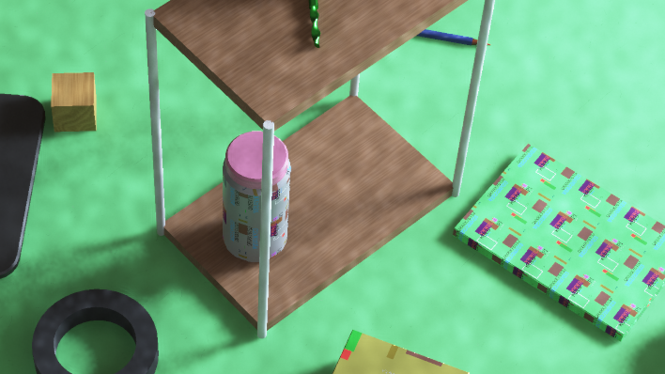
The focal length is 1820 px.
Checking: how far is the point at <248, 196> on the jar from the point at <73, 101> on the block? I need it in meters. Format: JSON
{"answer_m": 0.26}
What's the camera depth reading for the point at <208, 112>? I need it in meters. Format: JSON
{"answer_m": 1.85}
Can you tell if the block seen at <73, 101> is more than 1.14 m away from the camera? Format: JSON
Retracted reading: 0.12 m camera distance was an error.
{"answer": true}
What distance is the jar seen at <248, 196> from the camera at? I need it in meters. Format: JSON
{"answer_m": 1.64}
